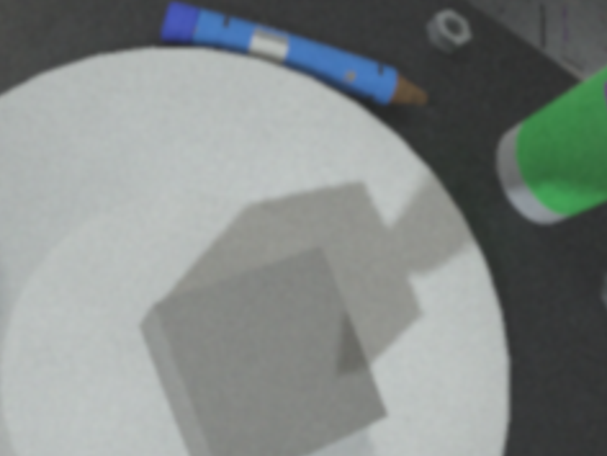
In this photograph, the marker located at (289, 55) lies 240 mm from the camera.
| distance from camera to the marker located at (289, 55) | 240 mm |
